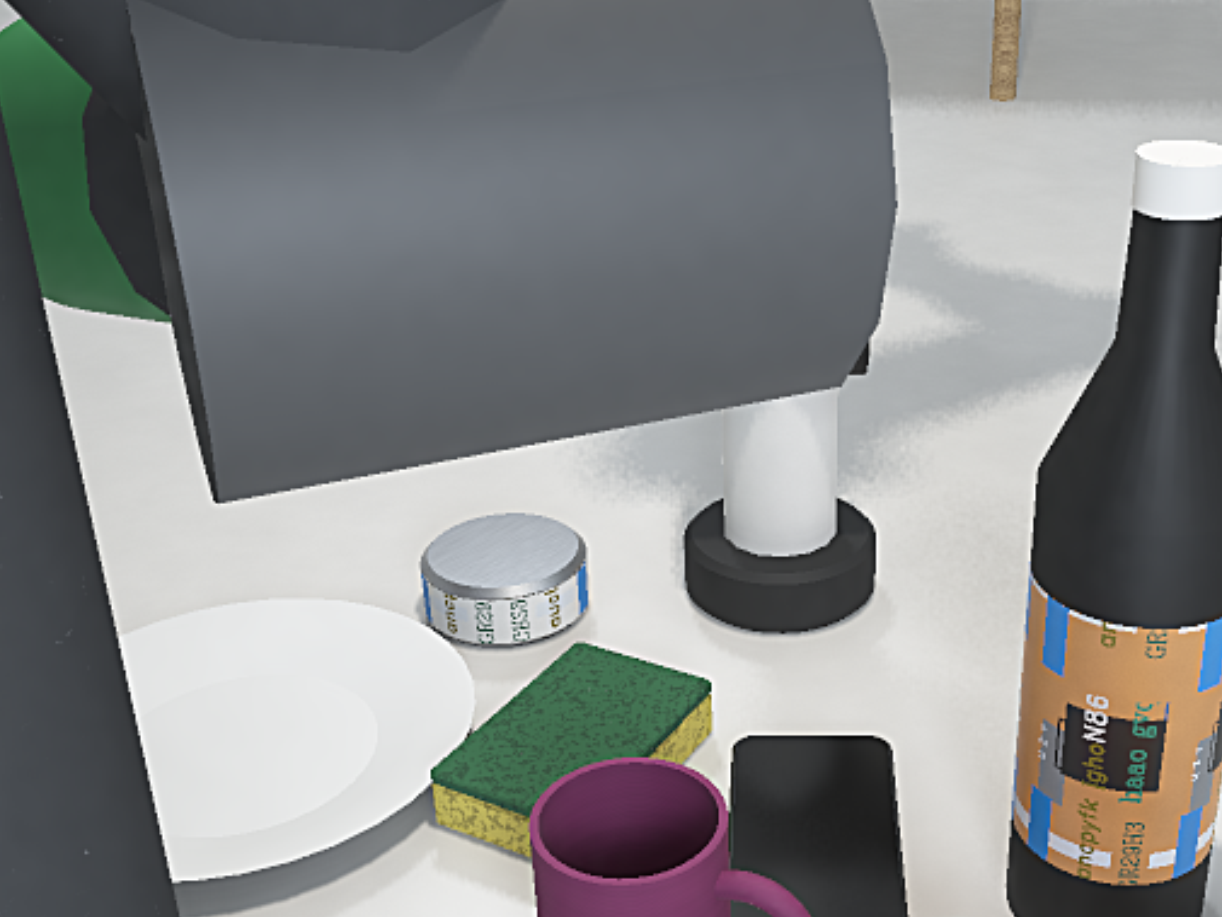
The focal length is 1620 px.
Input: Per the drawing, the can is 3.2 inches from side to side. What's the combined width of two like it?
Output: 6.4 inches.
